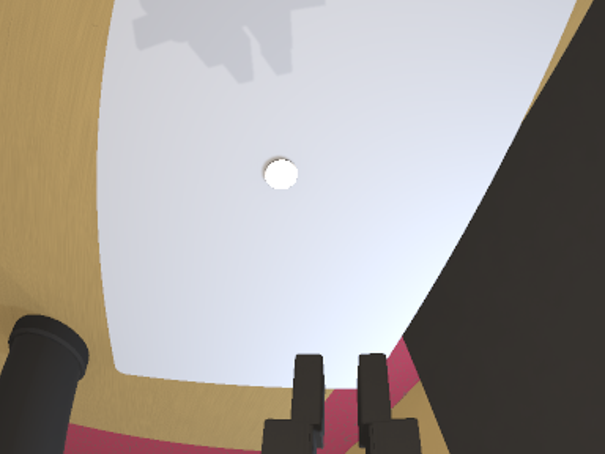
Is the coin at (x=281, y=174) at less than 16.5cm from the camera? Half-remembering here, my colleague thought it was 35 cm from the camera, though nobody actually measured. No.
